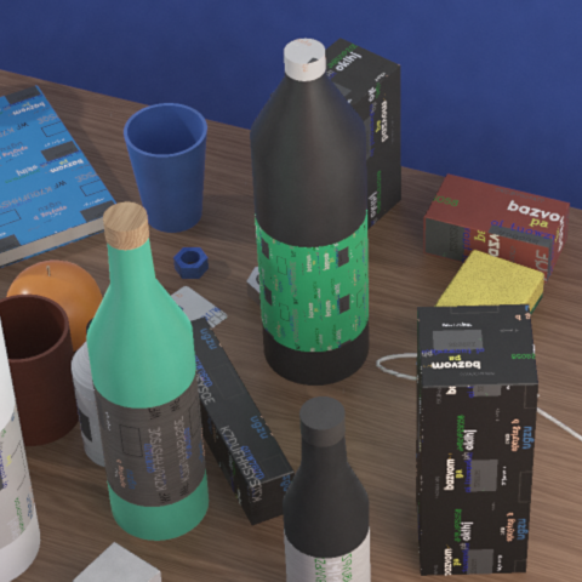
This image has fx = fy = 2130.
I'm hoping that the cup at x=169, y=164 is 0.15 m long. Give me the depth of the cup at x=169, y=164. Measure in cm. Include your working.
Actual size ≈ 11.3 cm
Edge pixels: (165, 103), (165, 232)
Size in the image = 232 - 103 = 129 px
Depth = focal length × actual size / size in the image = 2130 × 11.3 / 129 = 186.6 cm
